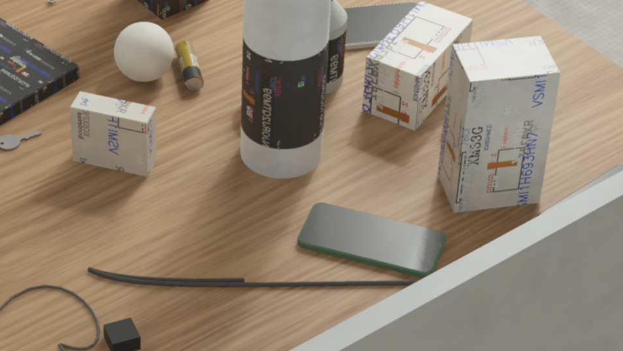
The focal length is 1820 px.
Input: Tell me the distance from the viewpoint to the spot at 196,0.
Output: I'd estimate 2.16 metres.
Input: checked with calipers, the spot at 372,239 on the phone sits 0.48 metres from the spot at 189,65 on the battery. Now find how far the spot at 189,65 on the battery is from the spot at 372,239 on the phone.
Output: It comes to 0.48 metres.
